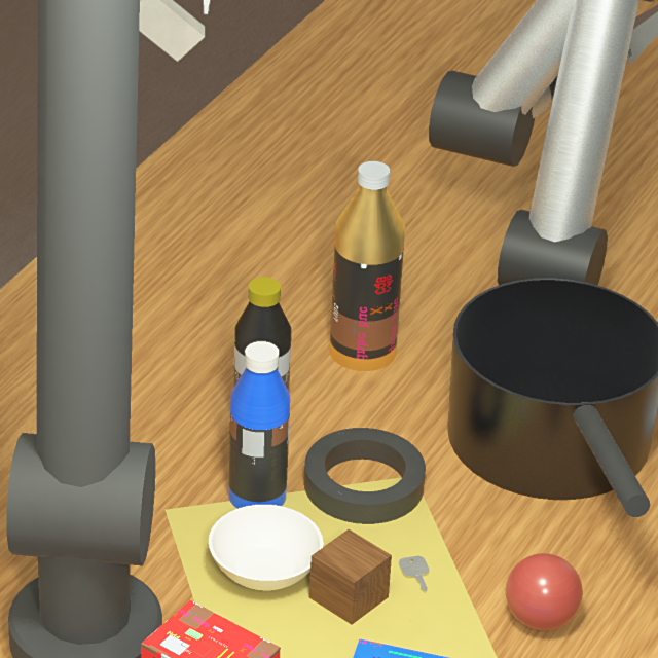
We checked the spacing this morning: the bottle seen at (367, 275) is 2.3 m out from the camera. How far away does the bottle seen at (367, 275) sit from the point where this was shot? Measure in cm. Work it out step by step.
Distance from the camera = 230.0 cm (your figure)
Answer: 230.0 cm
